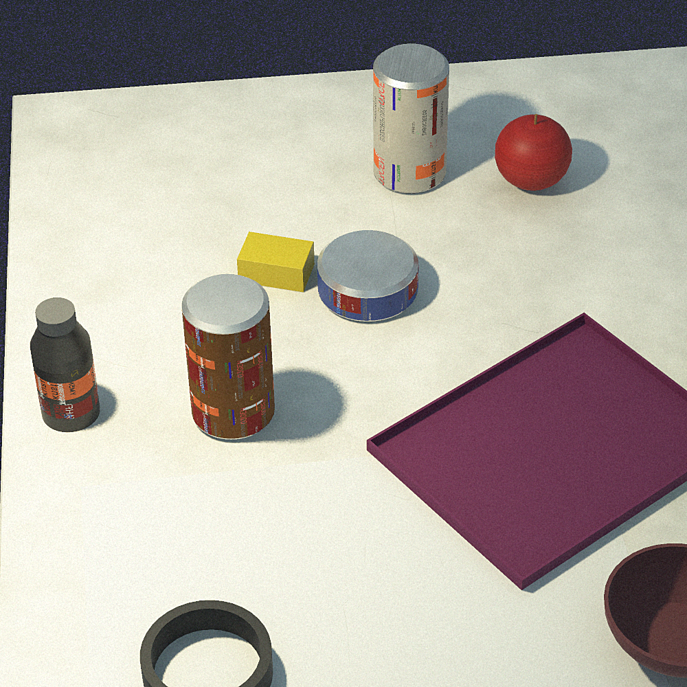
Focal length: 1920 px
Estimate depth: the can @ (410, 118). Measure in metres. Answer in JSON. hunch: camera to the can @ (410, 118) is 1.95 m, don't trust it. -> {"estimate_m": 1.66}
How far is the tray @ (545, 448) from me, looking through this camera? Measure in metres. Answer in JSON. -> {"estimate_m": 1.49}
